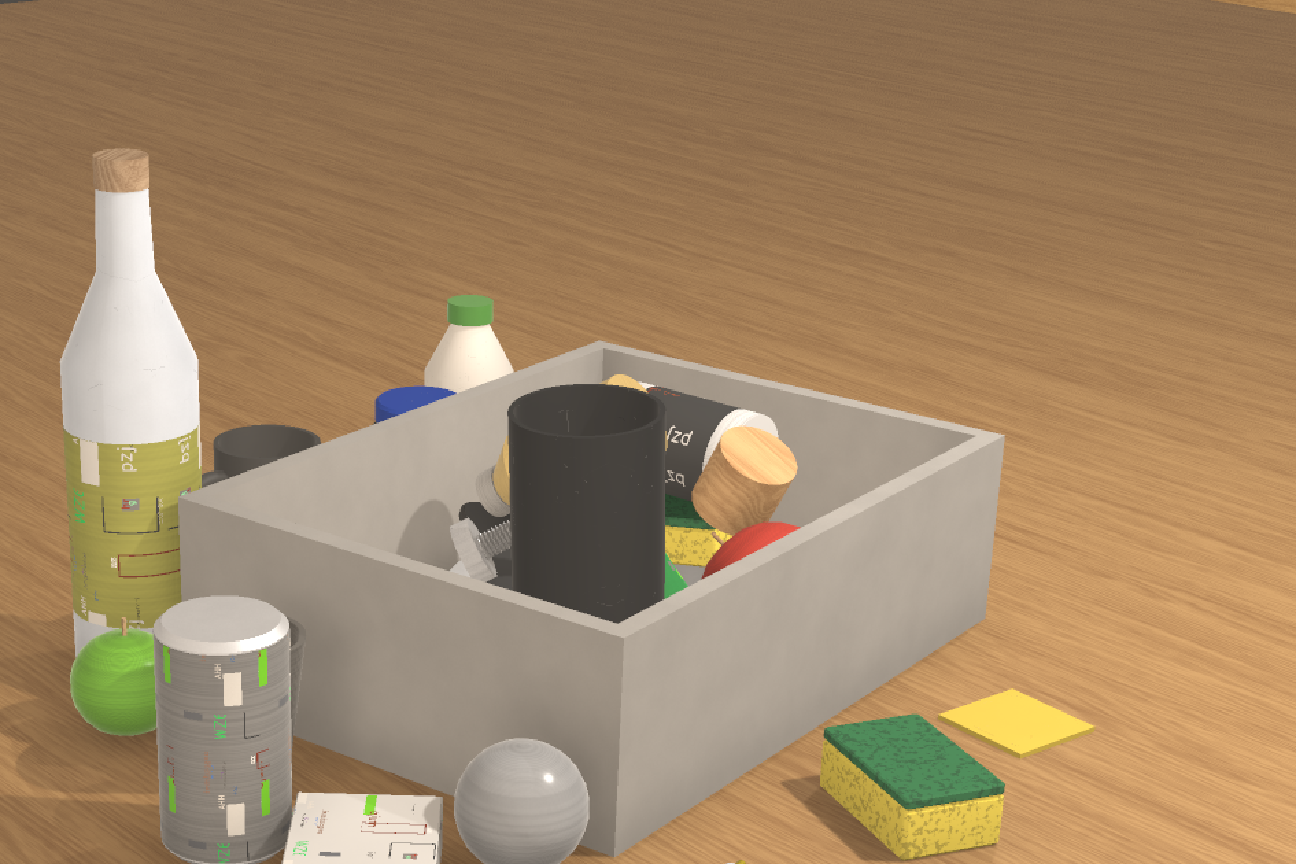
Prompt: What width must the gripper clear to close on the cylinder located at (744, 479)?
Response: About 1.8 in.

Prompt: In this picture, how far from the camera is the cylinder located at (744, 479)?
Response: About 53.6 in.

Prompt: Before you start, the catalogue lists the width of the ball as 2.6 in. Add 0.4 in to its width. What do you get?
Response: 3 in.

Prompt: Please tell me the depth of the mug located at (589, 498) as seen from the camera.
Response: About 50.2 in.

